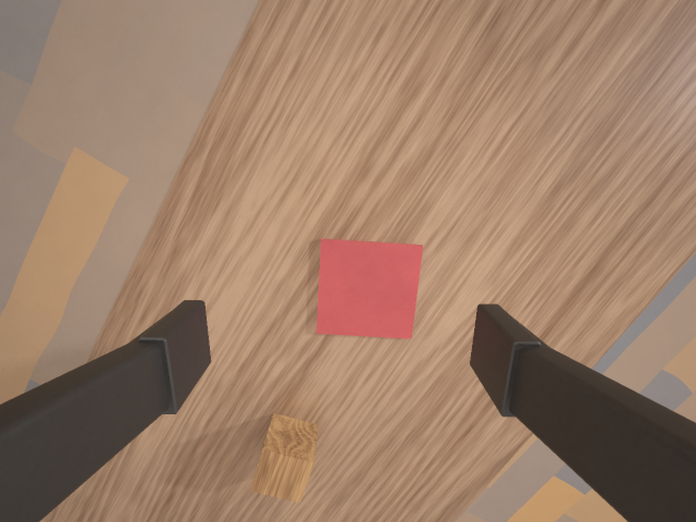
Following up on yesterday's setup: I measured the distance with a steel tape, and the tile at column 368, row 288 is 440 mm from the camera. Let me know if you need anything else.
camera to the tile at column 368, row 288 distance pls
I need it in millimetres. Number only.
440
